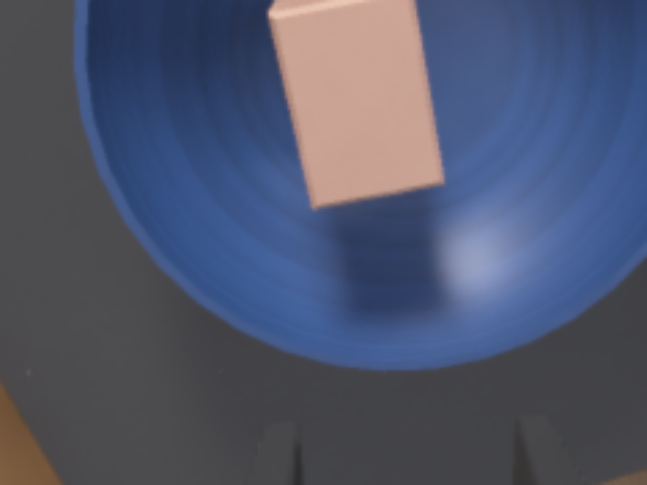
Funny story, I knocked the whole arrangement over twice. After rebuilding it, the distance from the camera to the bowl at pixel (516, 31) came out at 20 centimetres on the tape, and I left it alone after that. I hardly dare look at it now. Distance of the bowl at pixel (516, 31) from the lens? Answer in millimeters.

200mm.

